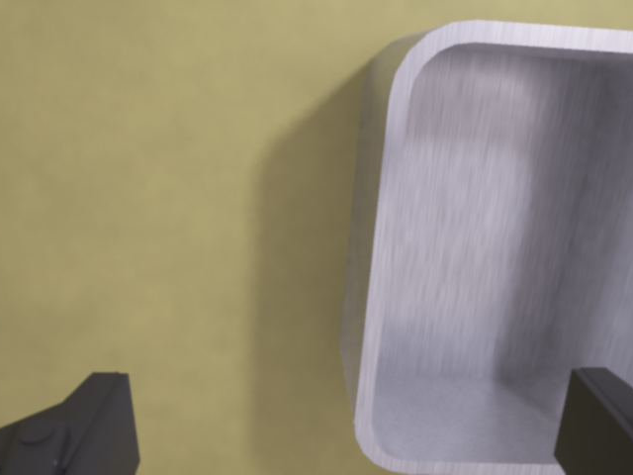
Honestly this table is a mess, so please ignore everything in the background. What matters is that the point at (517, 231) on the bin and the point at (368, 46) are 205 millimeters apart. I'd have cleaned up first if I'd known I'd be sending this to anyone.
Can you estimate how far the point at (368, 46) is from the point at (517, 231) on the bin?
205 millimeters.
